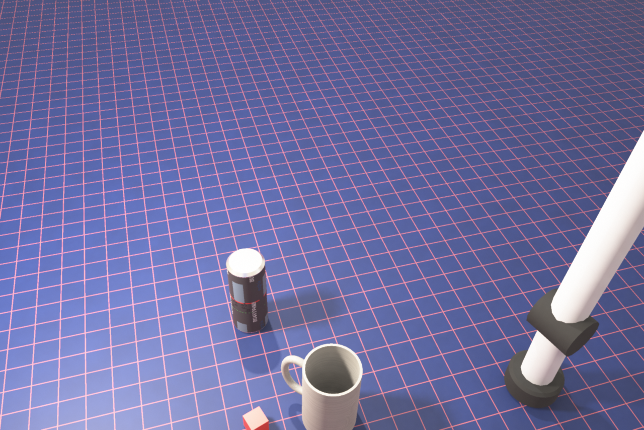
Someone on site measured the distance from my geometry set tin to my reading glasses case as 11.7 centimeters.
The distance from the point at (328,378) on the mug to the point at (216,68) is 91.8 centimeters.
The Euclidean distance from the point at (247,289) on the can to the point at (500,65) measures 101.2 centimeters.
